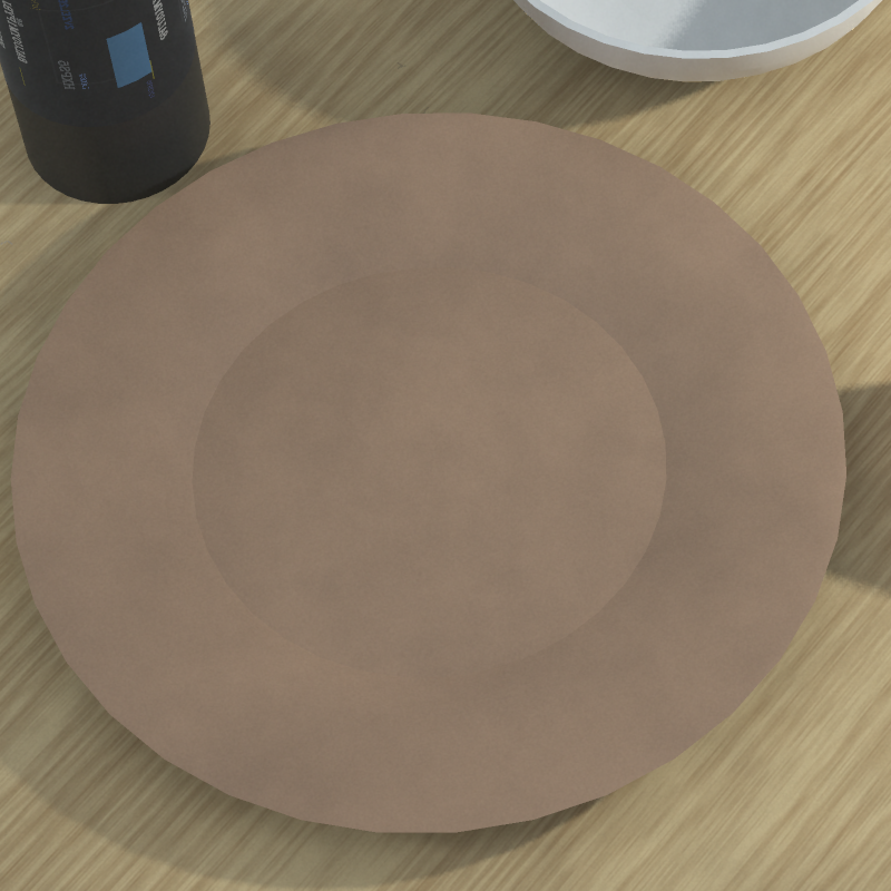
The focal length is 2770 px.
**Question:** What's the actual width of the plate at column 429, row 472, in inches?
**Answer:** 9.5 inches.

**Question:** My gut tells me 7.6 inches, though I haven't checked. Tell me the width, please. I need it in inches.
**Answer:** 9.5 inches.

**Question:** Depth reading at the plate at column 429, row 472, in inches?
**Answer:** 32.2 inches.

